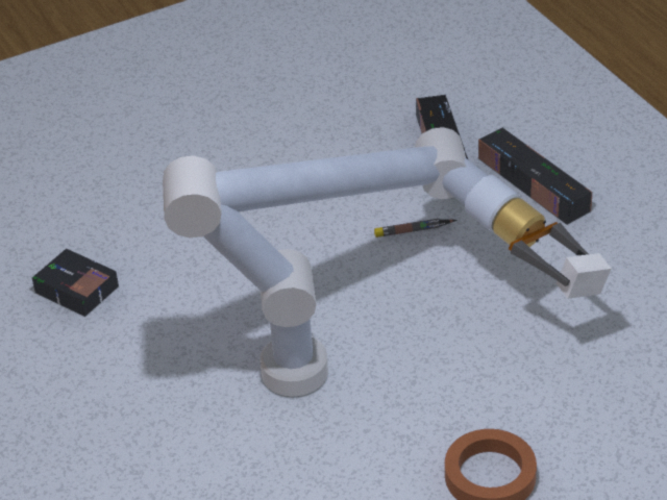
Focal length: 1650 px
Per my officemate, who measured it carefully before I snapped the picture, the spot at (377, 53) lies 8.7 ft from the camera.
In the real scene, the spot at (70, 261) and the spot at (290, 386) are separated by 1.3 ft, point to point.
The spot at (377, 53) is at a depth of 8.7 ft.
